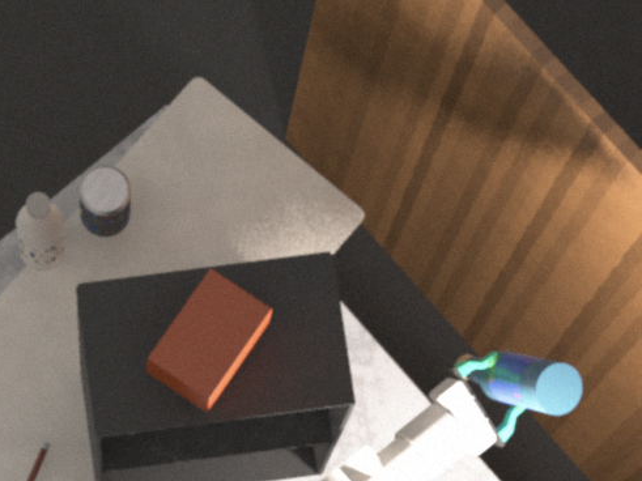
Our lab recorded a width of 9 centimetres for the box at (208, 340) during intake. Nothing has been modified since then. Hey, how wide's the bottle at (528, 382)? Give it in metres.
0.06 m
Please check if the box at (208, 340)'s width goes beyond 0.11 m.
no
